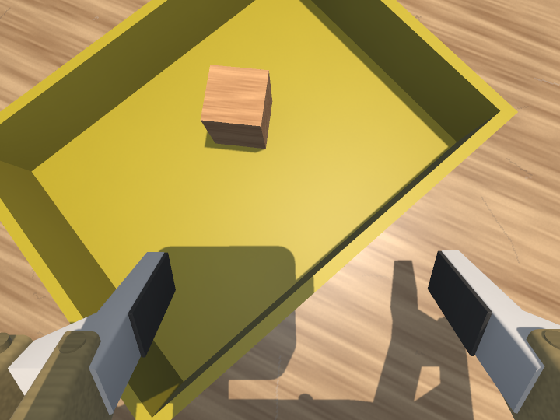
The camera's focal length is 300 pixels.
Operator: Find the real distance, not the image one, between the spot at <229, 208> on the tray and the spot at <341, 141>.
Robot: 2in.
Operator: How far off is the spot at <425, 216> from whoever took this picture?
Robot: 4.7in.
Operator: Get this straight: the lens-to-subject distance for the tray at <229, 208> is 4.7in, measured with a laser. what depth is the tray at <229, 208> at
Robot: 4.7in.
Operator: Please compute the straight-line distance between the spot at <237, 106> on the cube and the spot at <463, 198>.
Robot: 3.7in.
